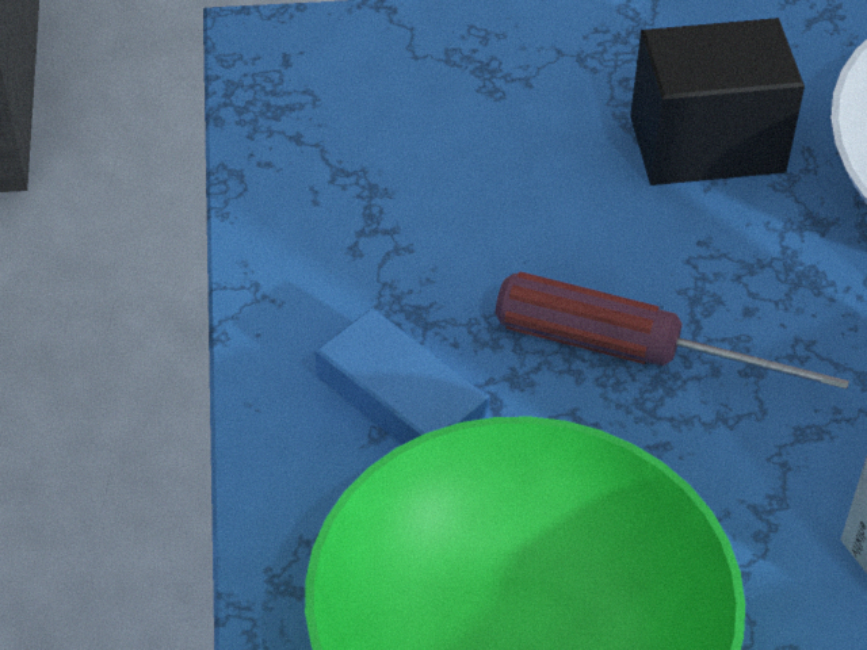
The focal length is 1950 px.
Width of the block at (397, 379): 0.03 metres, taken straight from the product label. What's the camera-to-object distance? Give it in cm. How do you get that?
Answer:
Physical size ~ 3.0 cm (given)
Edge pixels: (373, 420), (427, 349)
Size in the image = sqrt((427 - 373)**2 + (420 - 349)**2) = 89 px
Depth = focal length * physical size / size in the image = 1950 * 3.0 / 89 = 65.7 cm
